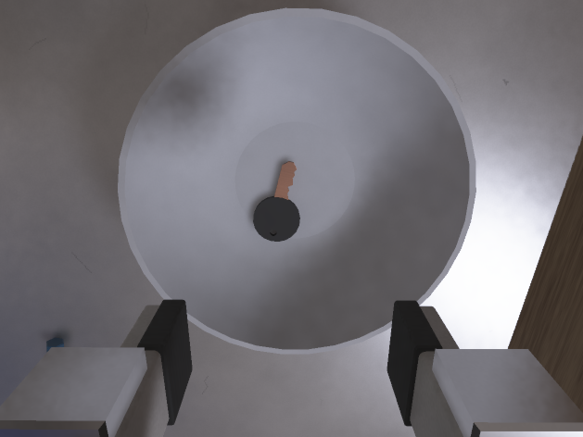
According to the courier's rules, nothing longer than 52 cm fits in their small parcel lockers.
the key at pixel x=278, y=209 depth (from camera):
22.5 cm.
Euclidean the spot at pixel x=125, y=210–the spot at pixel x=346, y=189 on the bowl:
11.7 cm.
